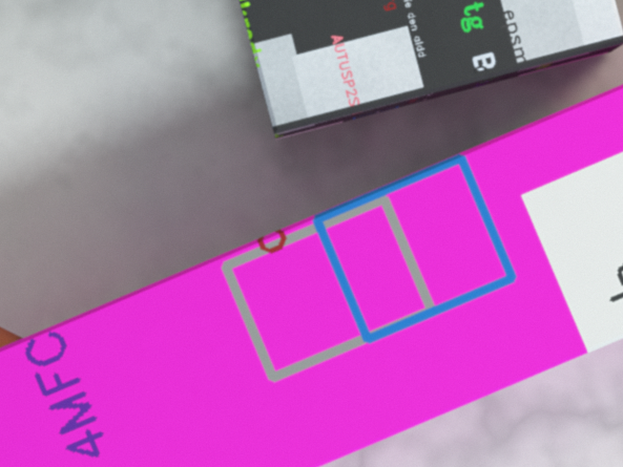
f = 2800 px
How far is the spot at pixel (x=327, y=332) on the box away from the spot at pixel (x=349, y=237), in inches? 0.8
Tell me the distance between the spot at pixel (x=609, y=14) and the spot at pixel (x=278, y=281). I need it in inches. 3.4
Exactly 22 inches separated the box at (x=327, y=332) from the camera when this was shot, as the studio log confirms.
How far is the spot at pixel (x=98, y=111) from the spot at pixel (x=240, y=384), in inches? 2.9
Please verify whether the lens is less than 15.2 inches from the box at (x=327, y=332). no
